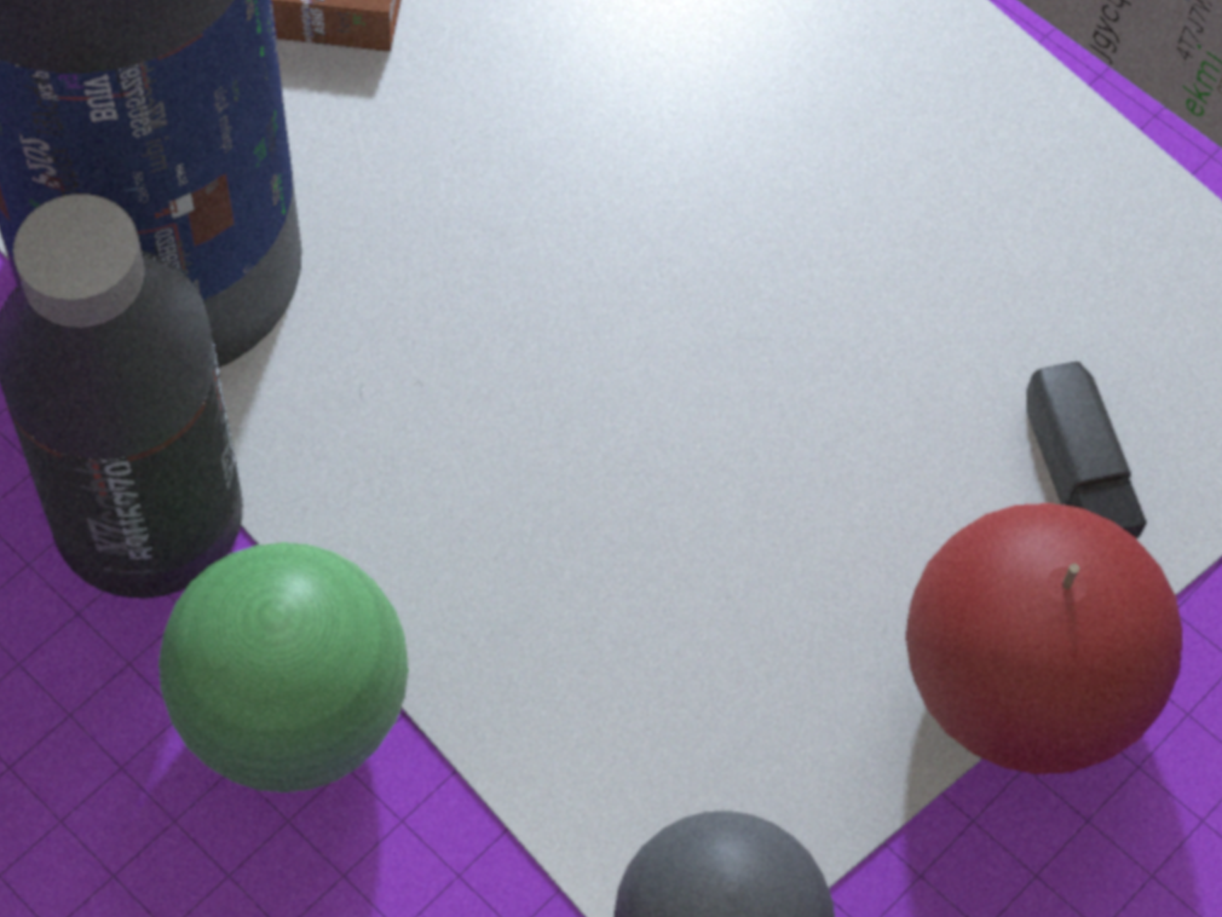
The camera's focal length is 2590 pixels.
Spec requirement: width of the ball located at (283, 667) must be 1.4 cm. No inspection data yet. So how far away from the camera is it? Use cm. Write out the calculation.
True size ≈ 6.4 cm
Opposite edges: (161, 681), (405, 653)
Size in pixels = √((405 − 161)² + (681 − 653)²) = 246 px
Distance = focal length × true size / size in pixels = 2590 × 6.4 / 246 = 67.4 cm
